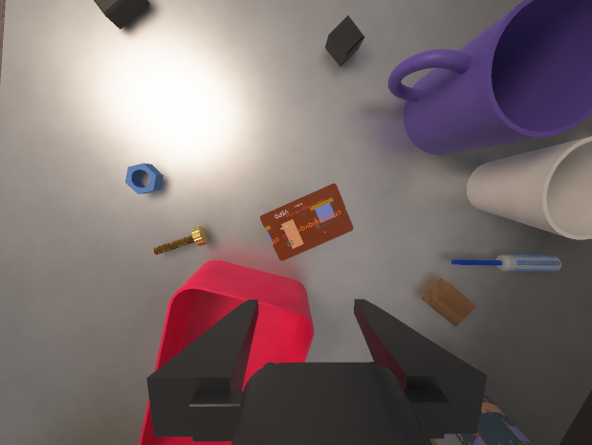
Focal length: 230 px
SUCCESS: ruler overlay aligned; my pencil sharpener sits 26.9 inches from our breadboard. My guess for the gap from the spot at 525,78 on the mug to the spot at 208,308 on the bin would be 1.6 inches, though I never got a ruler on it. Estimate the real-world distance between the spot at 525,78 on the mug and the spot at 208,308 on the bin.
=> 13.9 inches
